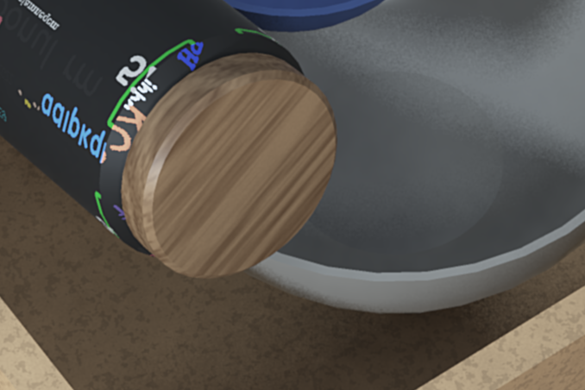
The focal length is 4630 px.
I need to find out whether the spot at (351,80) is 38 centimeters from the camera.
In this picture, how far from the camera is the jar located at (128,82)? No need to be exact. 131 centimeters.
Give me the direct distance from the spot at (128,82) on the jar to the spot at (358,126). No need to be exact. 19 centimeters.
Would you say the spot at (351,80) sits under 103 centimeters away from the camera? No.
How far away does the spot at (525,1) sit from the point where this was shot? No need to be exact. 149 centimeters.
